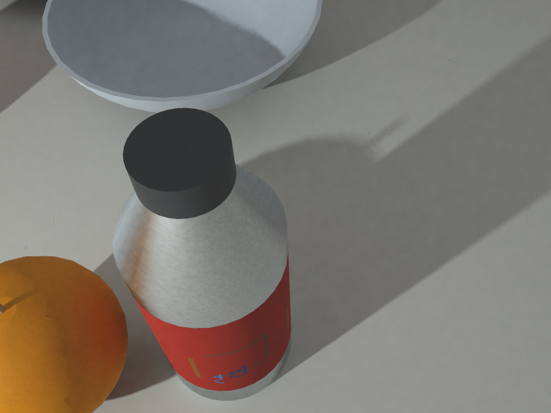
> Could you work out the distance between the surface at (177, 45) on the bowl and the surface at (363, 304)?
21.8 cm
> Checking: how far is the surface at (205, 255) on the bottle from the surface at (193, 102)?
15.4 cm
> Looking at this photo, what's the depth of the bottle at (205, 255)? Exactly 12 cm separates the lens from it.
12 cm
